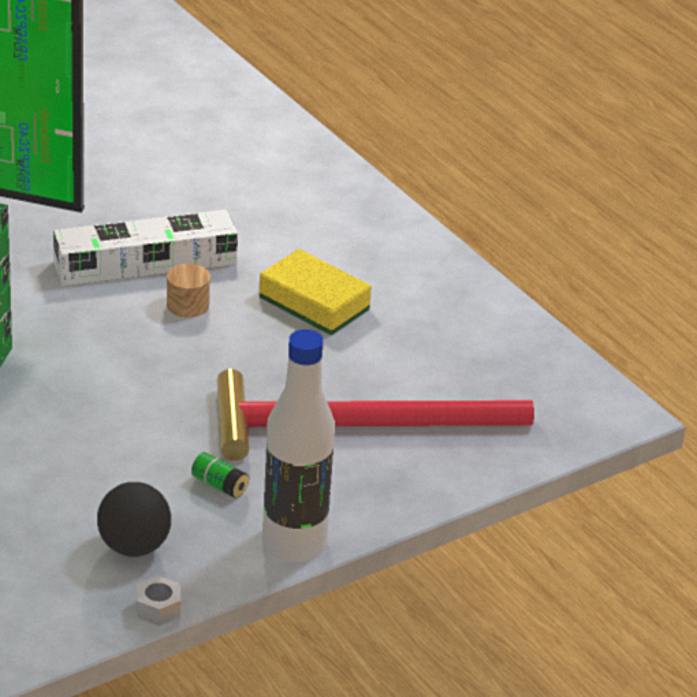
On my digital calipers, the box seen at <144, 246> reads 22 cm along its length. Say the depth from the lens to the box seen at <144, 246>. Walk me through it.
Actual size = 22.0 cm (from the question)
Edges: (53, 258), (236, 235)
Size in the image = sqrt((236 - 53)^2 + (258 - 235)^2) = 184 px
Focal length: about 2530 px
Distance from the camera = focal length * actual size / size in the image = 2530 * 22.0 / 184 = 302.5 cm
